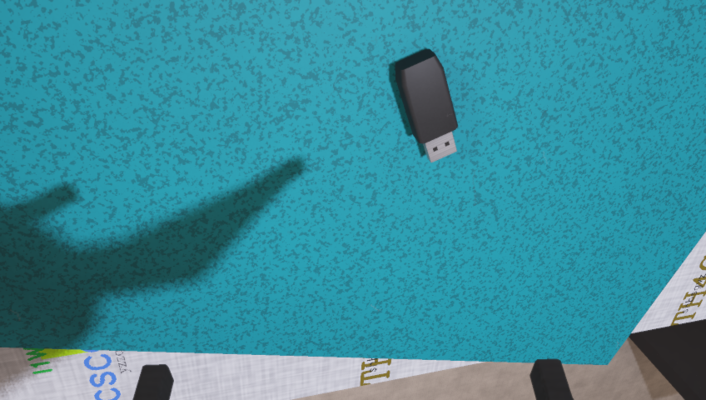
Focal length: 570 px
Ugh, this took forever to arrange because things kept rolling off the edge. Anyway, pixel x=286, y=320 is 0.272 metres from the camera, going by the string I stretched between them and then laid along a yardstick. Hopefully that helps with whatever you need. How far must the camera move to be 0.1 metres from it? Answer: 0.172 metres
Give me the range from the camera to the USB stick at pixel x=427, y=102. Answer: 0.216 metres
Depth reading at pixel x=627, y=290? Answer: 0.331 metres
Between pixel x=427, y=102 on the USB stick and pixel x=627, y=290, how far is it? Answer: 0.196 metres
